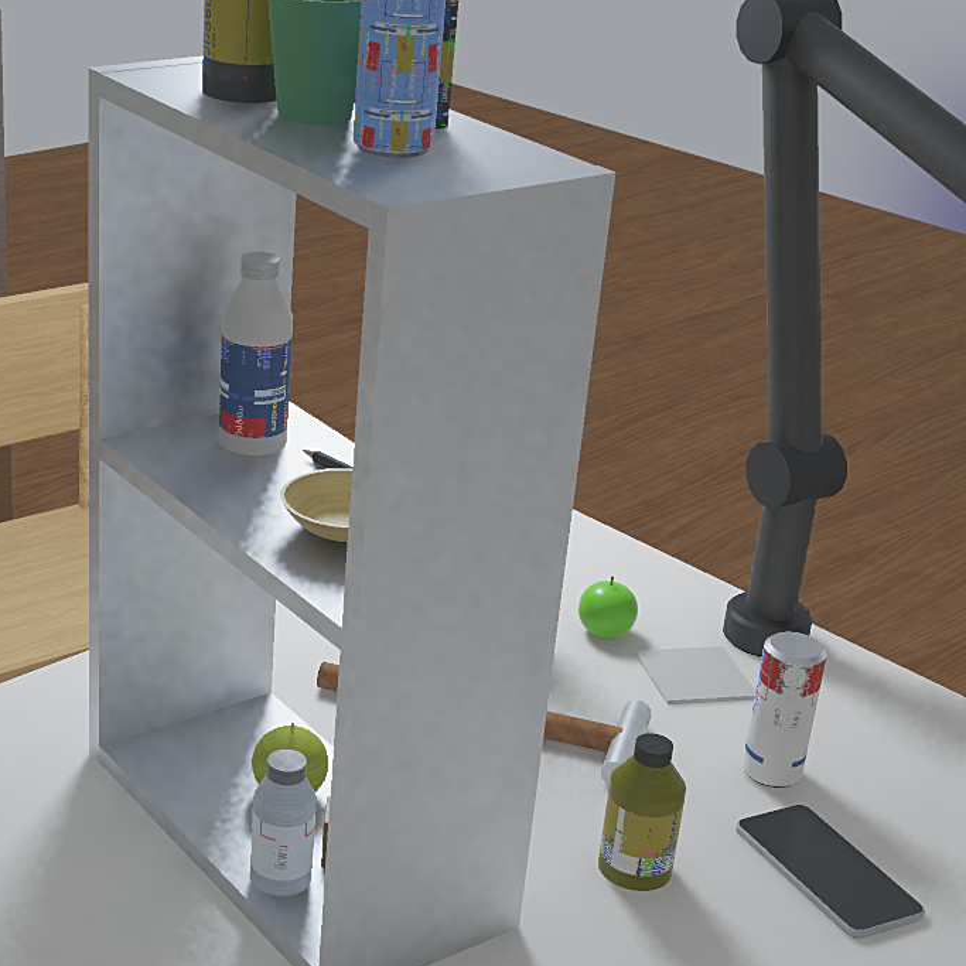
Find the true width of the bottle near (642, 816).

0.06 metres

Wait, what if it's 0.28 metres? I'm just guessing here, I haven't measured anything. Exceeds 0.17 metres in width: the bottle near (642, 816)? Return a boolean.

false

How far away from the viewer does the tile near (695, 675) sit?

1.8 metres

